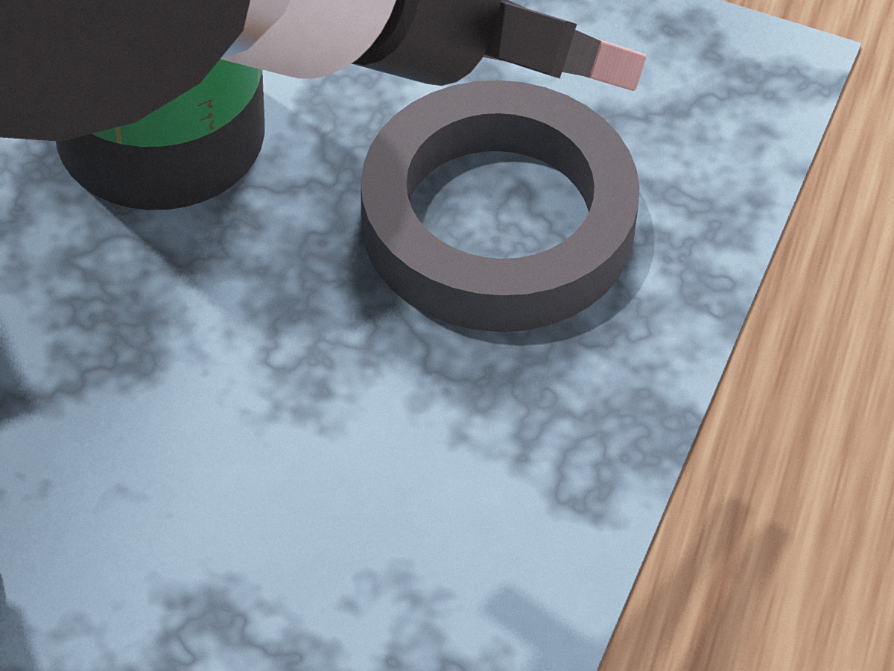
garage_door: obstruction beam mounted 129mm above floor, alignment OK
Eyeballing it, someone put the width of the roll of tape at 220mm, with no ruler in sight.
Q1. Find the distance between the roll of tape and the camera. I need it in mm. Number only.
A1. 1036

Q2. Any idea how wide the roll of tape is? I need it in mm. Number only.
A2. 111

